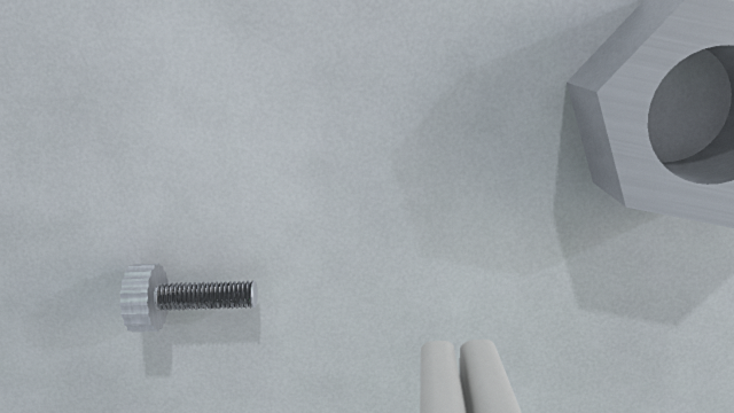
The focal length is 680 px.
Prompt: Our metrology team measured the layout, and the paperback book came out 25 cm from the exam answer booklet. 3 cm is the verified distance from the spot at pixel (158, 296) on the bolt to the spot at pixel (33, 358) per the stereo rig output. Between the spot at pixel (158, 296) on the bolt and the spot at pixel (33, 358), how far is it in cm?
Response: 3 cm

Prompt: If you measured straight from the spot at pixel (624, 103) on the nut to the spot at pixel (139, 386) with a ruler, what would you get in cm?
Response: about 9.2 cm

